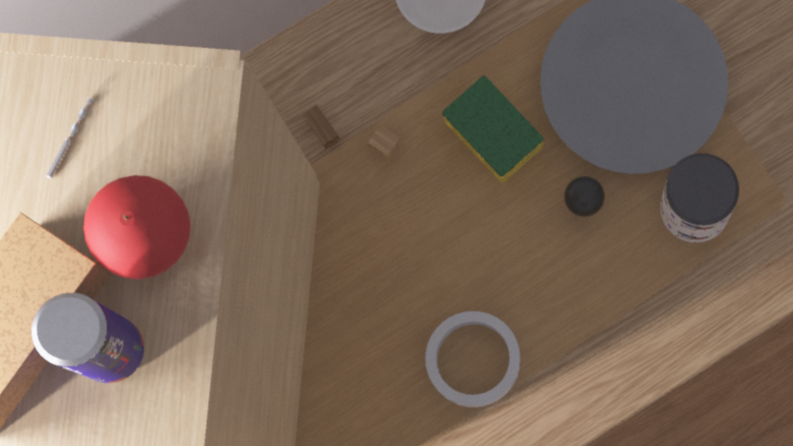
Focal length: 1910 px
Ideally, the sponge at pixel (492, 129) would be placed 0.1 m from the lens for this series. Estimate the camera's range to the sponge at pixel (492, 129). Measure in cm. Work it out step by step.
Real size ≈ 6.4 cm
Edge pixels: (470, 149), (515, 107)
Size in pixels = √((515 - 470)² + (149 - 107)²) = 62 px
Distance from the camera = focal length · real size / size in pixels = 1910 · 6.4 / 62 = 197.2 cm
